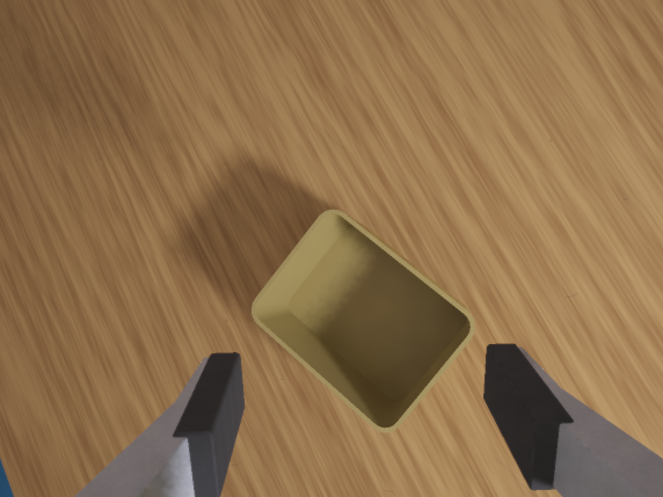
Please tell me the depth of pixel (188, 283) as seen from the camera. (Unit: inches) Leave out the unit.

14.1

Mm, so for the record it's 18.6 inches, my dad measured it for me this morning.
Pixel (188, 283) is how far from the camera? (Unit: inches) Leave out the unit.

18.6

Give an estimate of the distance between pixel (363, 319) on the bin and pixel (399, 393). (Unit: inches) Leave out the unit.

2.6

